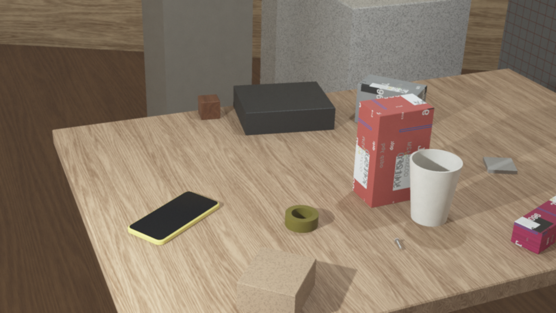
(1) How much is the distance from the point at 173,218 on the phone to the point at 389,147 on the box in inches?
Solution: 13.5 inches
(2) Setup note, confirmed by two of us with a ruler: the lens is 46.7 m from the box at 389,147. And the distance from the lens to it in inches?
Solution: About 46.7 inches, going by the photo. Is 46.7 m a typo?
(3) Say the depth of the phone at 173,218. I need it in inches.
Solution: 45.9 inches
